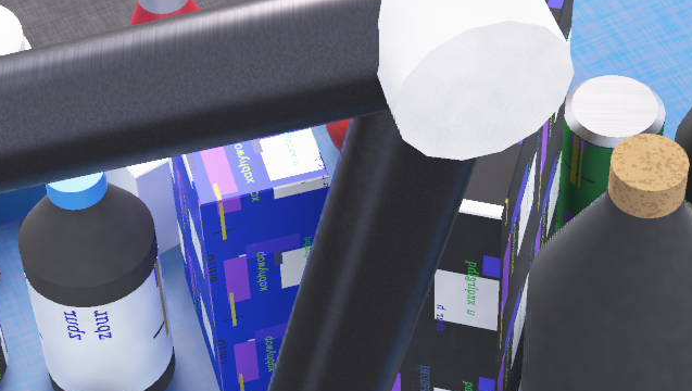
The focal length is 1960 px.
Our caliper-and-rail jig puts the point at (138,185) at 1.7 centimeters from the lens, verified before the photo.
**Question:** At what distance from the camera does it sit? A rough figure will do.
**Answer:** About 109 centimeters, going by the photo. Is 1.7 centimeters a typo?

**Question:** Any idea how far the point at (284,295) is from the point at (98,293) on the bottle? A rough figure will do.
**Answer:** approx. 9 centimeters

